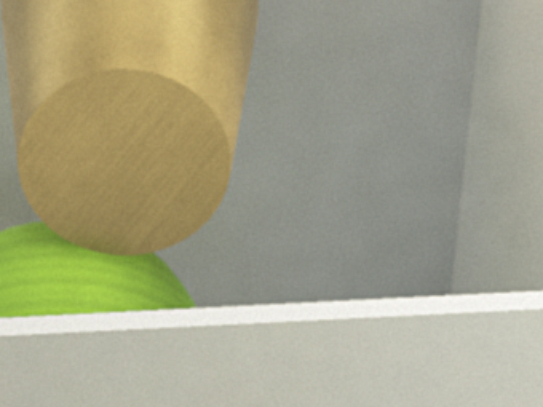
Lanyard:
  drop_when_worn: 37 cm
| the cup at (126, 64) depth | 47 cm |
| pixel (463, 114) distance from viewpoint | 63 cm |
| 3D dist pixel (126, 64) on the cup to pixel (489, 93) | 16 cm |
